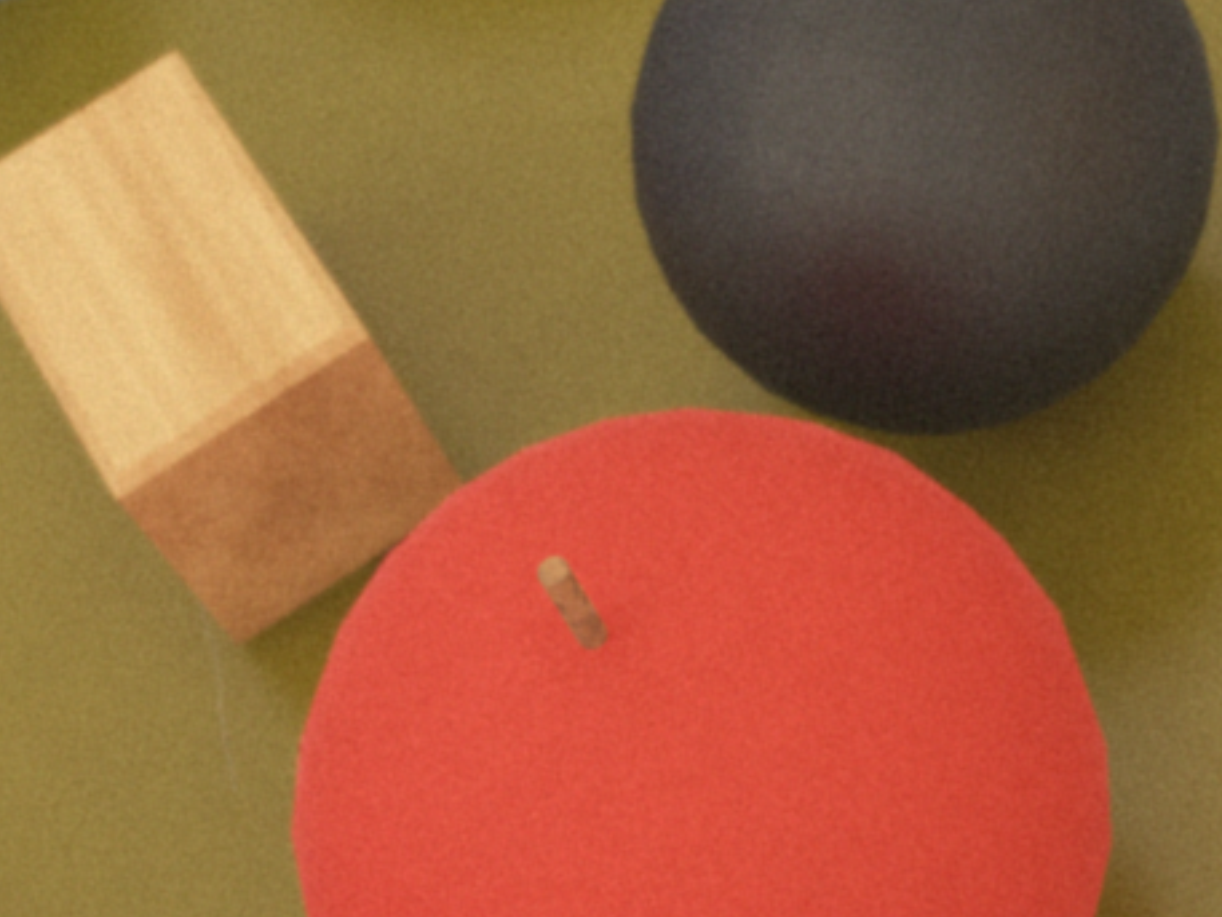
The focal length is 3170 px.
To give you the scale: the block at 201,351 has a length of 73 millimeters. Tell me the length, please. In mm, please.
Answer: 73 millimeters.
